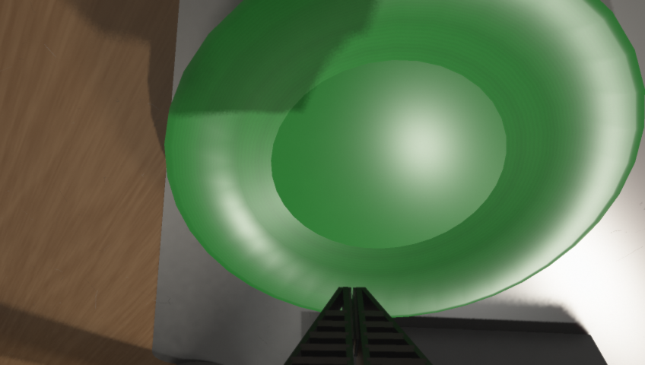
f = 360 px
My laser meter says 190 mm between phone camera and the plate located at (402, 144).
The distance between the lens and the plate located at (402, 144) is 190 mm.
